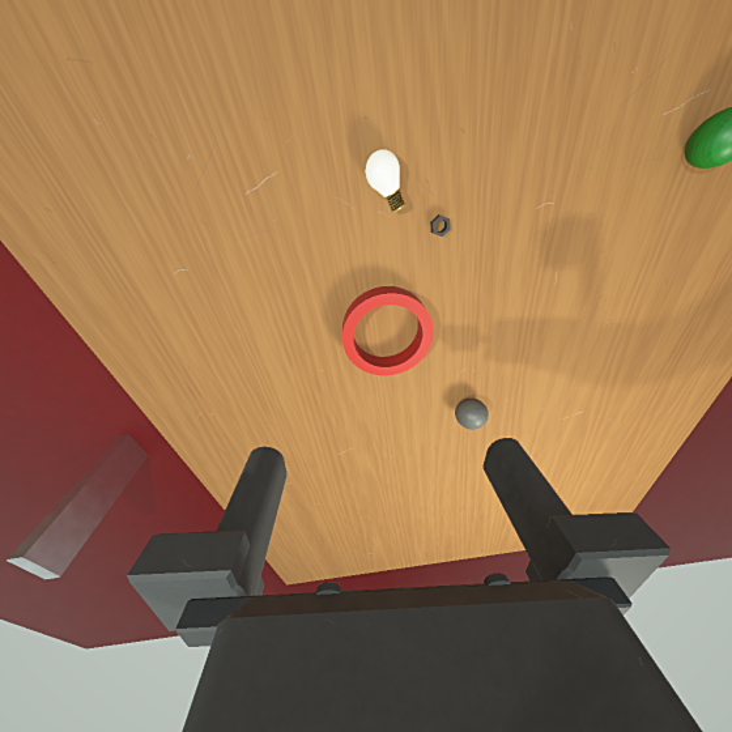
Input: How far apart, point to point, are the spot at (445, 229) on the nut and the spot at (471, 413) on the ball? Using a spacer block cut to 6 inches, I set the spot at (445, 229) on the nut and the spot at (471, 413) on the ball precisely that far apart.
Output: 6 inches
